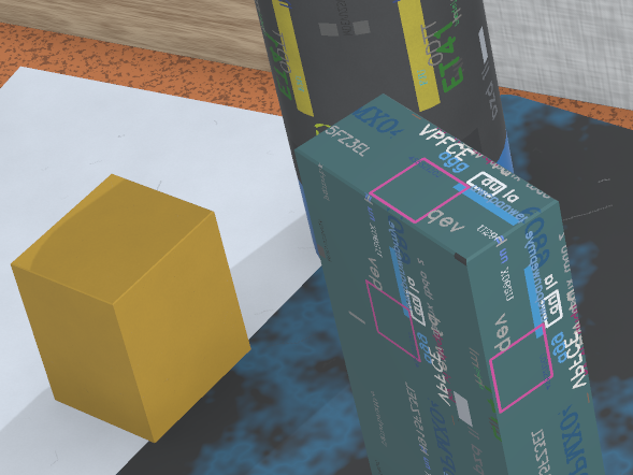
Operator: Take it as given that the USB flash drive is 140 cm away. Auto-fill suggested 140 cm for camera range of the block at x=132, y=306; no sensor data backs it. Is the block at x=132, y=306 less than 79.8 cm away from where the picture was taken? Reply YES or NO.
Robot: NO
